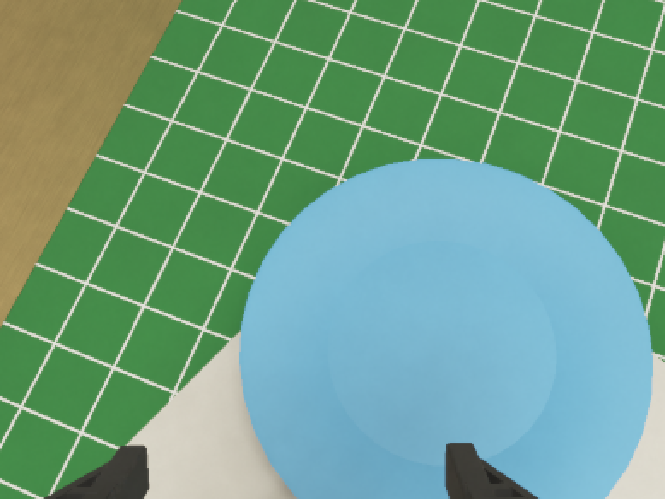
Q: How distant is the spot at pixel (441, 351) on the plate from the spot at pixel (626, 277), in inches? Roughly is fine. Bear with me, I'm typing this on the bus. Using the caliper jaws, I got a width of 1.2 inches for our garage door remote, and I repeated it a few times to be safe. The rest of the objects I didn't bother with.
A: ~4 inches
